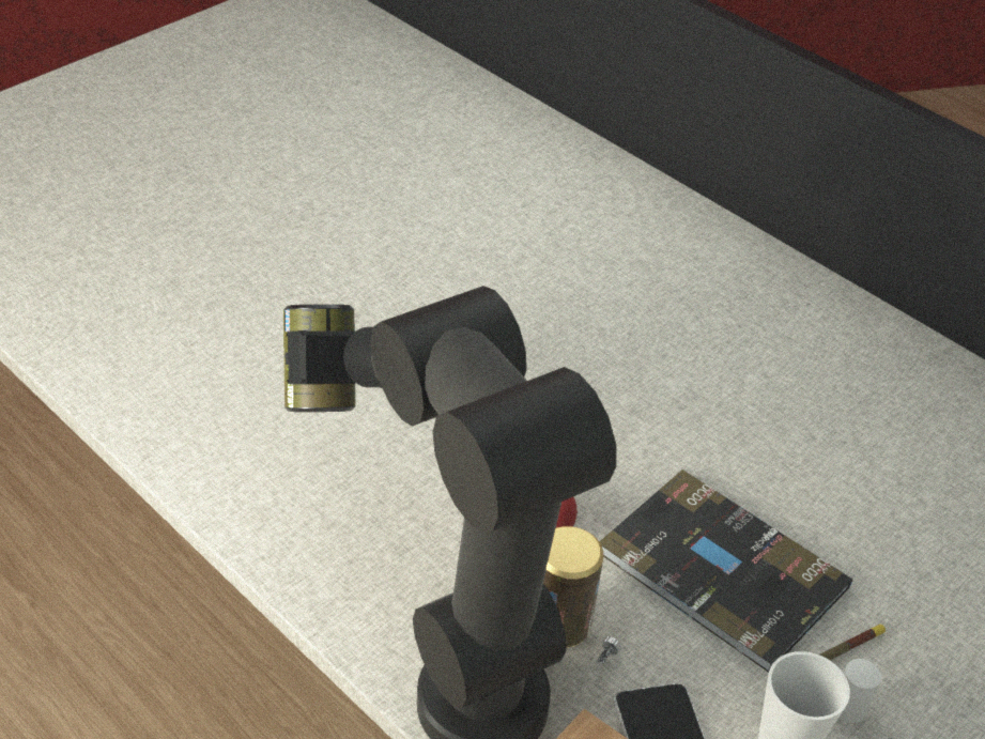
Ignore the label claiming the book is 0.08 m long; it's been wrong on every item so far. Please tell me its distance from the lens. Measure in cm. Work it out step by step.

Physical span ≈ 22.8 cm
Edges: (640, 505), (812, 627)
Span in the image = sqrt((812 - 640)^2 + (627 - 505)^2) = 211 px
Focal length ≈ 1400 px
Depth = focal length * physical span / span in the image = 1400 * 22.8 / 211 = 151.3 cm
